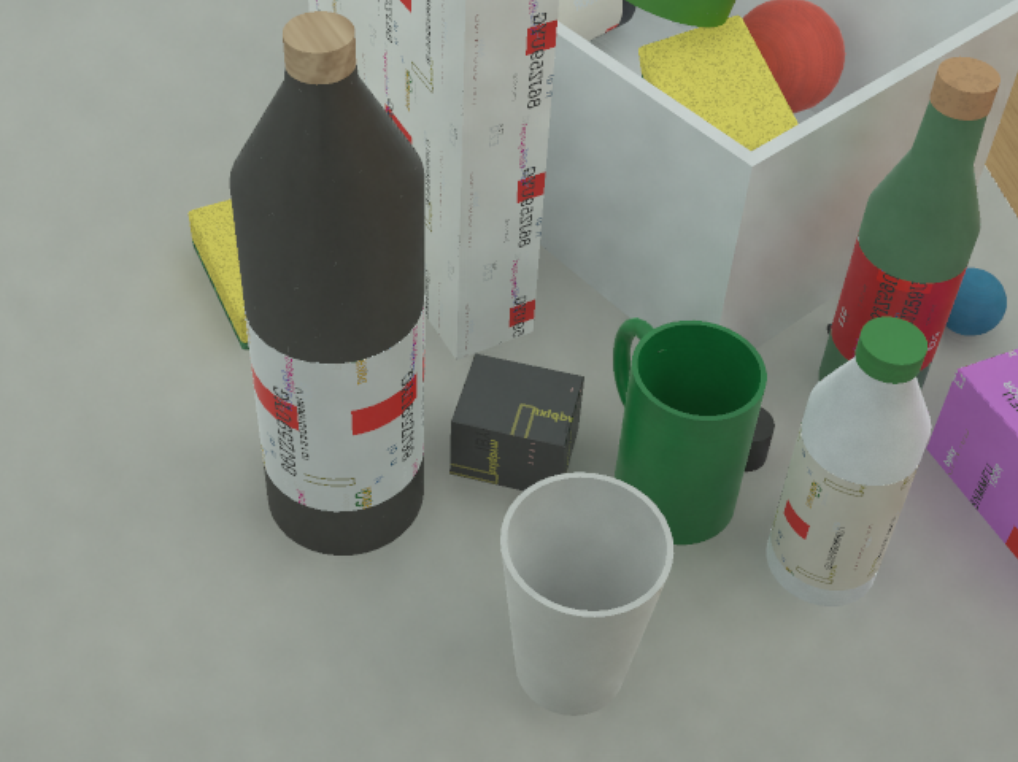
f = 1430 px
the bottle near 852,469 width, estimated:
5.6 centimeters.
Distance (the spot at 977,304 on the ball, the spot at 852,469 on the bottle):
24.2 centimeters.
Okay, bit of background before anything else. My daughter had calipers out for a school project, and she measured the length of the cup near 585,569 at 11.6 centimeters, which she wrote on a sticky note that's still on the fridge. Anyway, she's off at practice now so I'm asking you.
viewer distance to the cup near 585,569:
71.9 centimeters.
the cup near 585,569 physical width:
7.5 centimeters.
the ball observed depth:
86.9 centimeters.
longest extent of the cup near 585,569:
11.6 centimeters.
